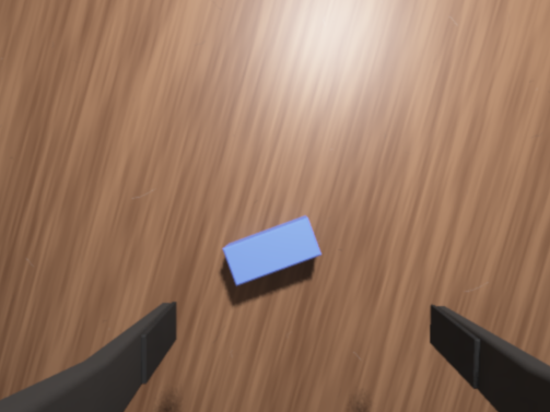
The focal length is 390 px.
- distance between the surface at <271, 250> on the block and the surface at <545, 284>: 19.9 cm.
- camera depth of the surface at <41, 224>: 29 cm.
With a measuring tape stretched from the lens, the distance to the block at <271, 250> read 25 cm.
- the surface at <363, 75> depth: 27.7 cm.
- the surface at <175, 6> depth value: 28 cm.
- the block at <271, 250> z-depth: 25 cm.
